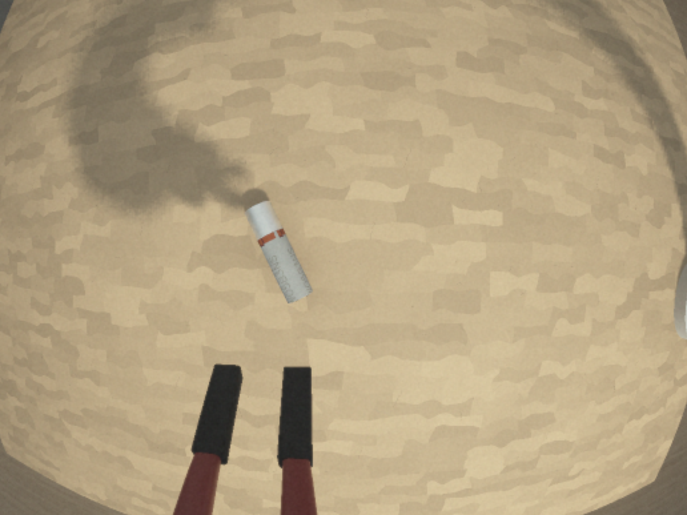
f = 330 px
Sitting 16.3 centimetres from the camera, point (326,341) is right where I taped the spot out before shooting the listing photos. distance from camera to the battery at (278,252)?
14.7 centimetres
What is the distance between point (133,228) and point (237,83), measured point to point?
9.9 centimetres
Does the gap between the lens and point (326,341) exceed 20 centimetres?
No
